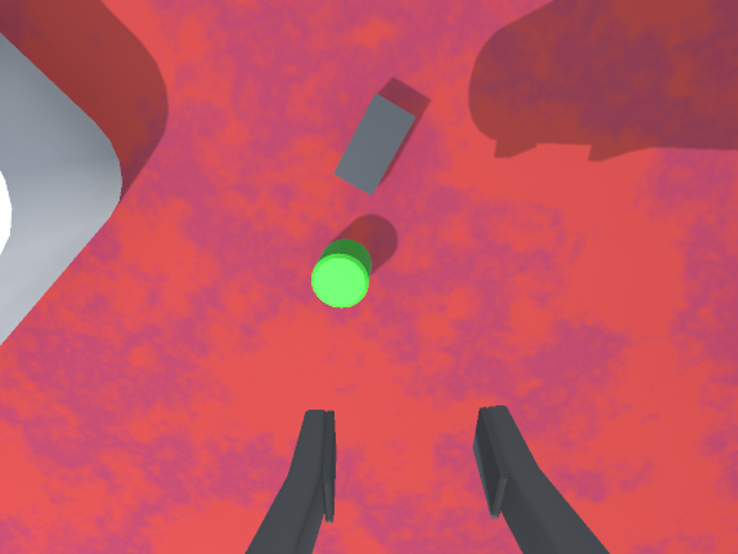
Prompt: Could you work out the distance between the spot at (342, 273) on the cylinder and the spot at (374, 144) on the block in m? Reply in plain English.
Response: Just about 0.054 m.

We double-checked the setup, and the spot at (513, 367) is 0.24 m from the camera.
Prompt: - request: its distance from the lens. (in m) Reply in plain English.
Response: The camera is 0.24 m from the spot at (513, 367).

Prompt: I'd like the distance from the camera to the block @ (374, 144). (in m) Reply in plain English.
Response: It's 0.193 m away.

